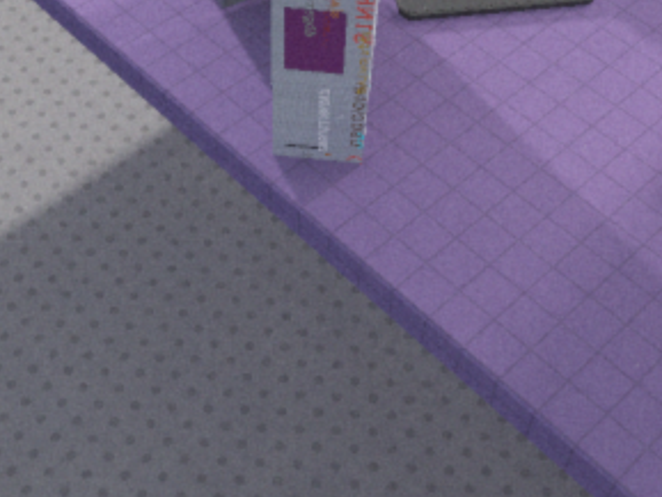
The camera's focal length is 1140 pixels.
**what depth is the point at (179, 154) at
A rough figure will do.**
The distance between the lens and the point at (179, 154) is 166 cm.

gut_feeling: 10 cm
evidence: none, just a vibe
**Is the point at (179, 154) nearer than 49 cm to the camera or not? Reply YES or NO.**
NO

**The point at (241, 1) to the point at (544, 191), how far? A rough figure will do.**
Measured in 3D, the distance from the point at (241, 1) to the point at (544, 191) is 26 cm.

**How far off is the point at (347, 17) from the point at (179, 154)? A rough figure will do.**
Measured in 3D, the distance from the point at (179, 154) to the point at (347, 17) is 106 cm.

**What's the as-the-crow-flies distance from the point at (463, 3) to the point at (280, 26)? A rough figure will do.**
In the real scene, the point at (463, 3) and the point at (280, 26) are separated by 21 cm, point to point.

